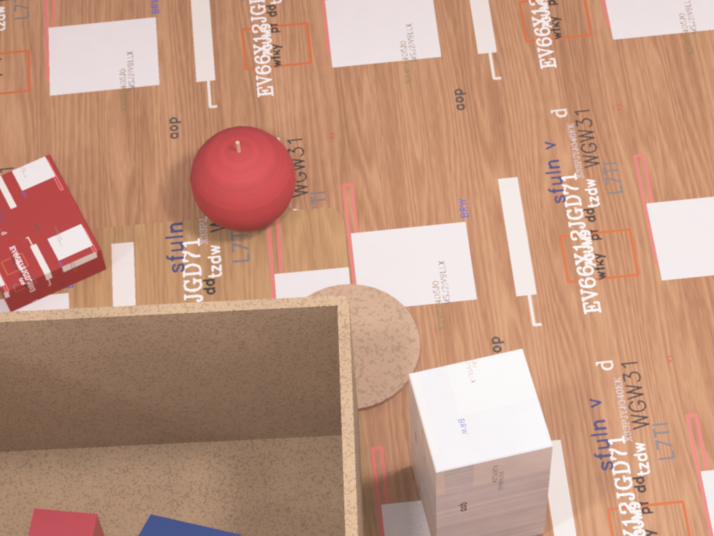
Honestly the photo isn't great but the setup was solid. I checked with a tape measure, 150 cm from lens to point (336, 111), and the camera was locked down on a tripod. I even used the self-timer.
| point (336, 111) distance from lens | 150 cm |
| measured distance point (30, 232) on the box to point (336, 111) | 24 cm |
